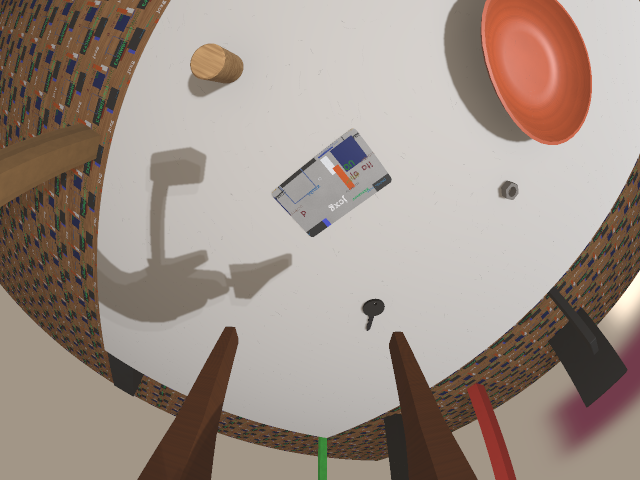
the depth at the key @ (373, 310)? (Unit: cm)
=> 27 cm from the camera.
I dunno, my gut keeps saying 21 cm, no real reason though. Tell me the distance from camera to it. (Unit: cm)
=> Depth: 27 cm.
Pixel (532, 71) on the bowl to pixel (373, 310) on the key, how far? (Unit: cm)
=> About 29 cm apart.
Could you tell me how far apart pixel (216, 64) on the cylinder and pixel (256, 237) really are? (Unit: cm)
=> They're about 15 cm apart.
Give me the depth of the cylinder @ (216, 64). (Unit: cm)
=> About 12 cm from the camera.
